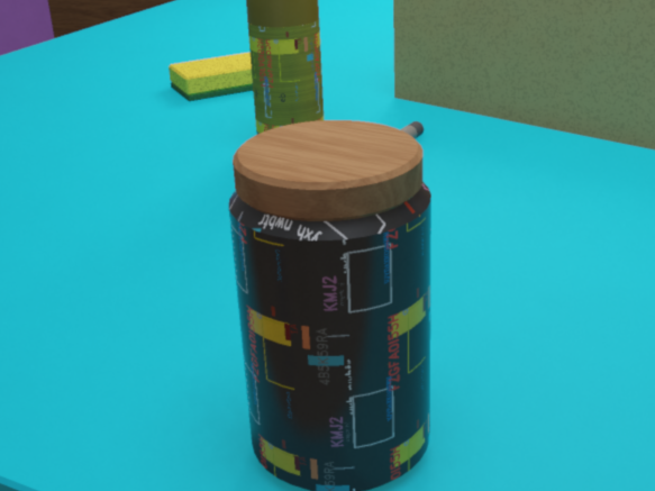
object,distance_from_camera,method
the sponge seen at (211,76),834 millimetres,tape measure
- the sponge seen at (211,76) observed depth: 834 millimetres
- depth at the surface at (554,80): 707 millimetres
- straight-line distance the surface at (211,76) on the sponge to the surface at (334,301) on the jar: 561 millimetres
